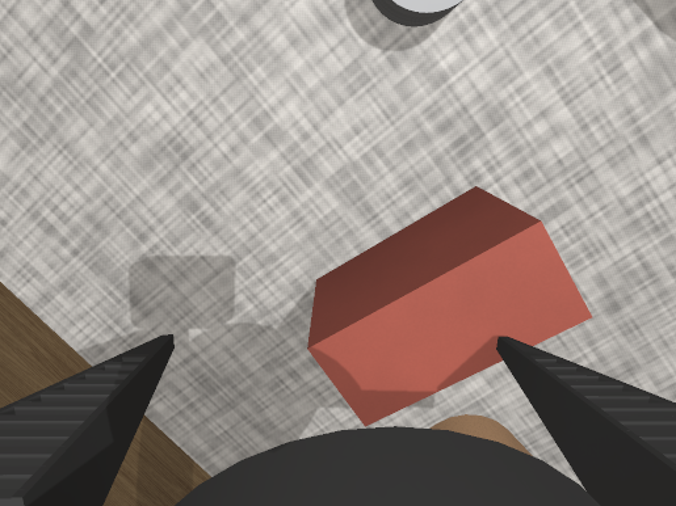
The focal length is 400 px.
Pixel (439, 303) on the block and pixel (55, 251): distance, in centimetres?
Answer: 17.7cm
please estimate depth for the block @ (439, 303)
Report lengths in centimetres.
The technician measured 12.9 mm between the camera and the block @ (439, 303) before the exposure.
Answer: Roughly 12.9cm. The 12.9 mm figure must have the wrong number or unit.
